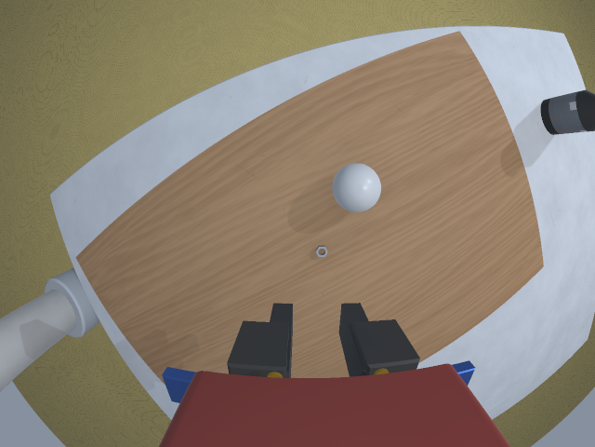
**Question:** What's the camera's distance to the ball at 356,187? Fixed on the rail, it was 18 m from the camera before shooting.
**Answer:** It looks closer to 18.4 cm, so I'd double-check that 18 m.

